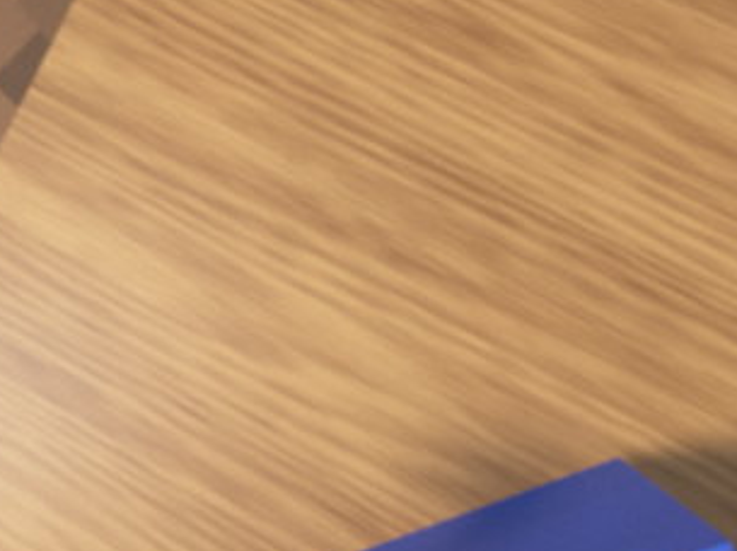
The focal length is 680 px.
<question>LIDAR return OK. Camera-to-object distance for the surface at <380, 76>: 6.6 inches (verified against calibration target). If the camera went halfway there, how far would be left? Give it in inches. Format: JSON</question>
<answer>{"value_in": 3.3}</answer>
